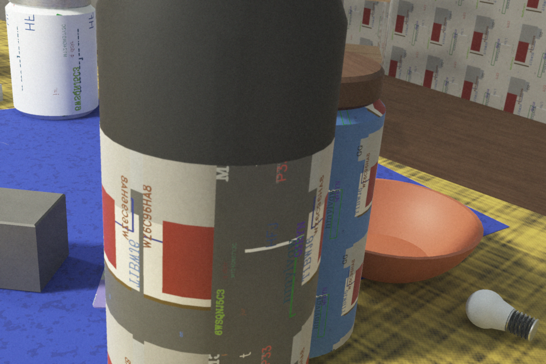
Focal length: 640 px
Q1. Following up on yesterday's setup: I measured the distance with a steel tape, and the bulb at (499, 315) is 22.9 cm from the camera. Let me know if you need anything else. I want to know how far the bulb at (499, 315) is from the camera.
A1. 22.9 cm

